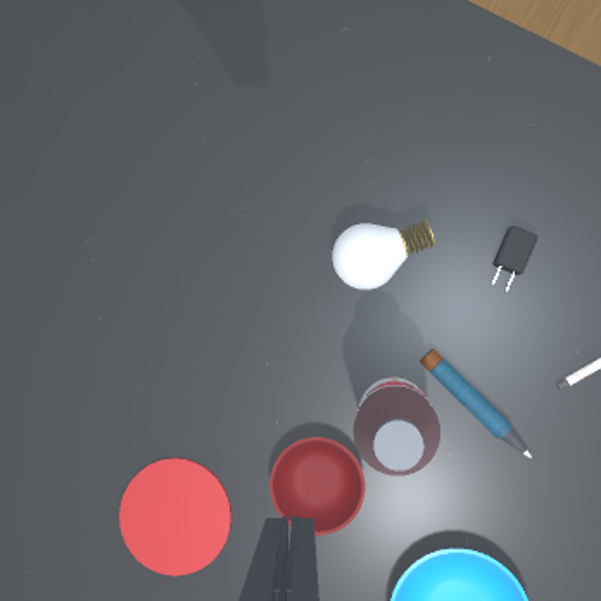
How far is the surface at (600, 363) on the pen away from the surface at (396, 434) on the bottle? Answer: roughly 24.6 centimeters
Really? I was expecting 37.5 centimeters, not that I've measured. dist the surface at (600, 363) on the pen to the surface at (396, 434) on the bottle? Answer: roughly 24.6 centimeters
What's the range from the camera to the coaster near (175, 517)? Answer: roughly 55.7 centimeters
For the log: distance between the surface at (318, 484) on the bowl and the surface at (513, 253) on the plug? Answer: roughly 26.4 centimeters
